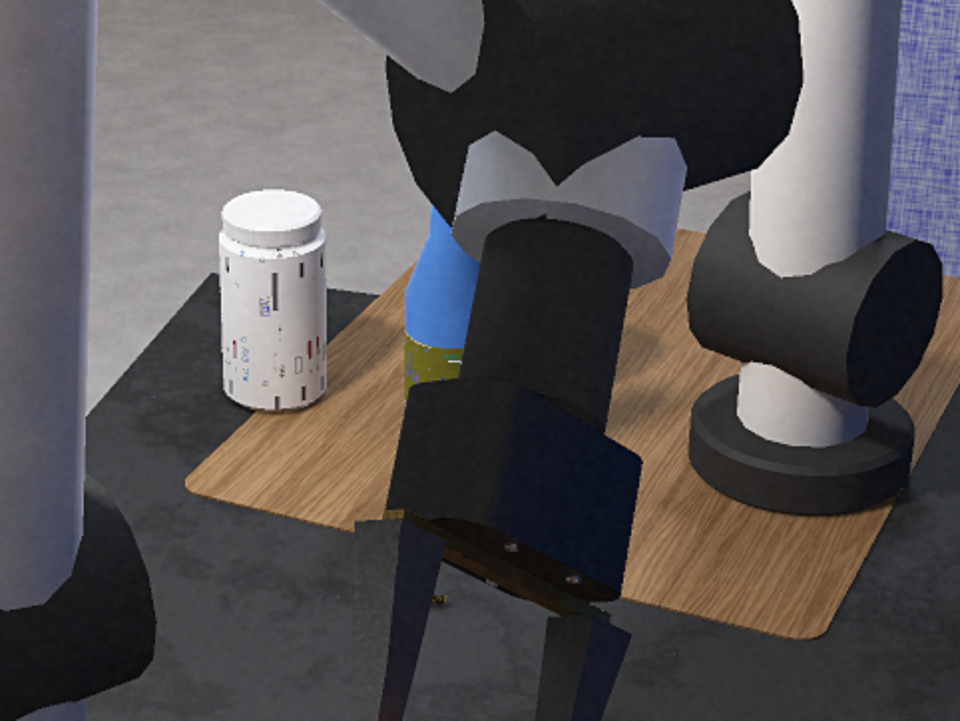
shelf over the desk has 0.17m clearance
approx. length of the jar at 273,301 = 0.15m
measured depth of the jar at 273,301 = 1.56m
